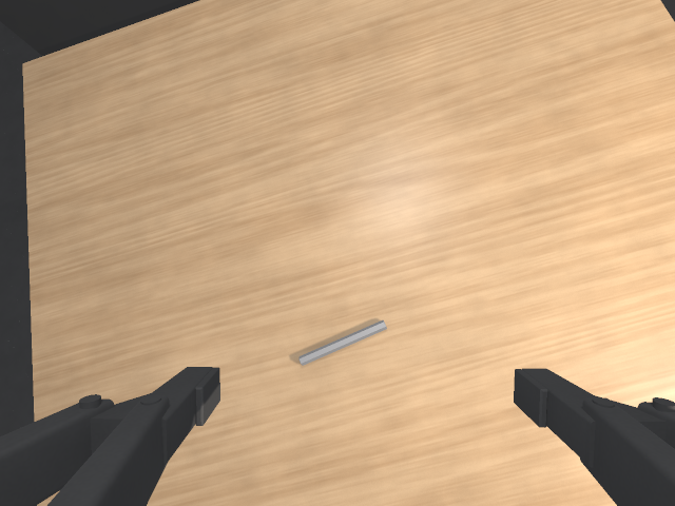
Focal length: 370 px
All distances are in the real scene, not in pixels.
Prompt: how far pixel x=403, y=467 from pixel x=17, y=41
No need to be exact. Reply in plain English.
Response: Taking depth into account, pixel x=403, y=467 and pixel x=17, y=41 are 2m apart.

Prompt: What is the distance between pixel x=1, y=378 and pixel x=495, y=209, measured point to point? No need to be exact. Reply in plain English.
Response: The vector from pixel x=1, y=378 to pixel x=495, y=209 has a length of 1.45m.

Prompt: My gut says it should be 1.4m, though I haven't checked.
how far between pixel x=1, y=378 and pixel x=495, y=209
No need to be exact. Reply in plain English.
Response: Measured point to point, pixel x=1, y=378 and pixel x=495, y=209 are 1.45m apart.

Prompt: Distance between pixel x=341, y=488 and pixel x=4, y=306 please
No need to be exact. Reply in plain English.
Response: Between pixel x=341, y=488 and pixel x=4, y=306, the distance is 1.36m.

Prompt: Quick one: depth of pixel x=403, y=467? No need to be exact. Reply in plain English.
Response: Pixel x=403, y=467 has a depth from the camera of 0.31m.

